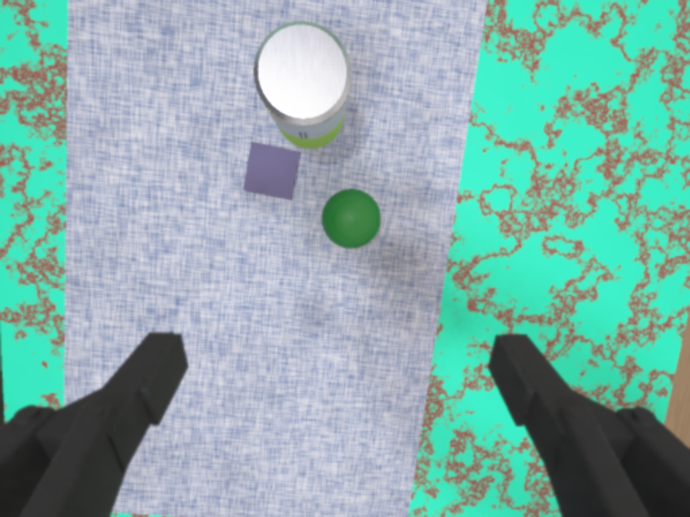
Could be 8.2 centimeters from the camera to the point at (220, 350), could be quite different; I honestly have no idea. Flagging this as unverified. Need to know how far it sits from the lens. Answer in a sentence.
The camera is 39.8 centimeters from the point at (220, 350).
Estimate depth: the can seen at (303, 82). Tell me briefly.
Looks like 24.9 centimeters.
